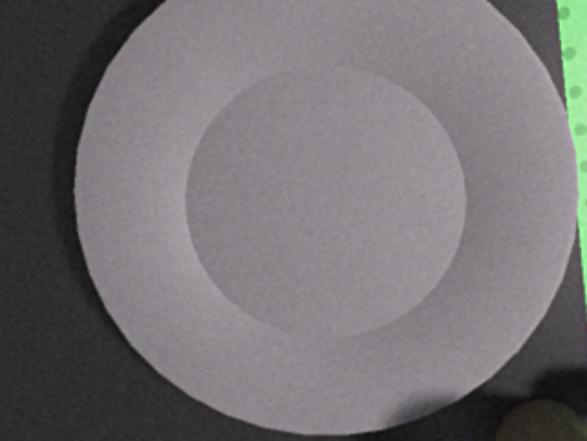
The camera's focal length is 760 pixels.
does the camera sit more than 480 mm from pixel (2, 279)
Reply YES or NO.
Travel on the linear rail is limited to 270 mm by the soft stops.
NO.
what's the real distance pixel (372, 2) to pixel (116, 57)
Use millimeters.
116 mm.
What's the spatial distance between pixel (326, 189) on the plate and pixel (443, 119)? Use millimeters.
64 mm.
